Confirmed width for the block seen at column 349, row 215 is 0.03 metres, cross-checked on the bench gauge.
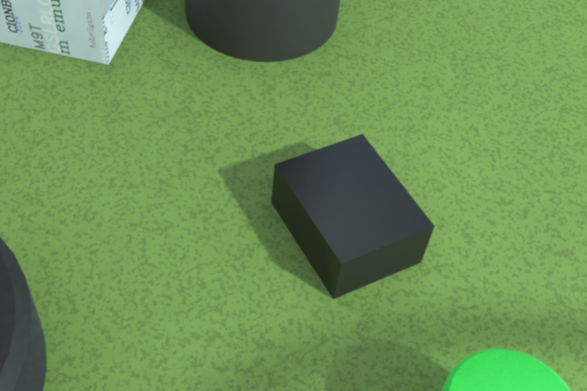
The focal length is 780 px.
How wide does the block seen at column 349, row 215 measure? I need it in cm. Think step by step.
Real span = 3.0 cm (from the question)
There's nothing to calculate: the width is 3.0 cm.
